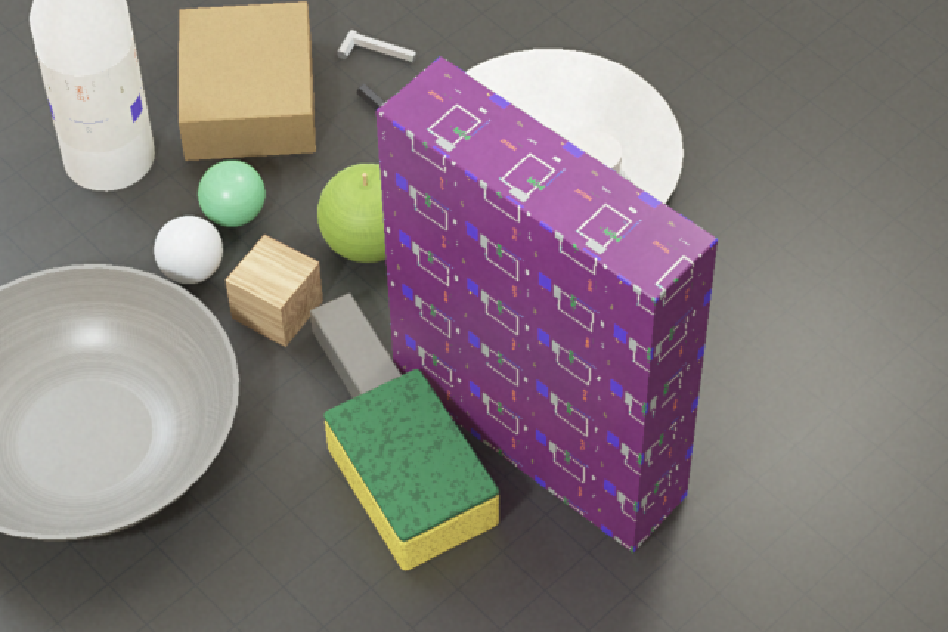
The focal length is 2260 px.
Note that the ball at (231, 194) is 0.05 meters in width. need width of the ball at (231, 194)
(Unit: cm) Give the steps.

Physical size = 5.0 cm, as given
There's nothing to calculate: the width is 5.0 cm.
